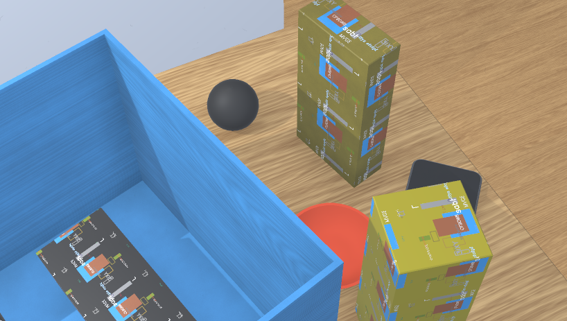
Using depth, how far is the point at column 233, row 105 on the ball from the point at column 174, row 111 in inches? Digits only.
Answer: 8
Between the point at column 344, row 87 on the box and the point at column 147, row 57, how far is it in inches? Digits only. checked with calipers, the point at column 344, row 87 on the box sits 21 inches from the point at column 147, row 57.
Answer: 21
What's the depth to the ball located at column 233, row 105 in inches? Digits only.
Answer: 33
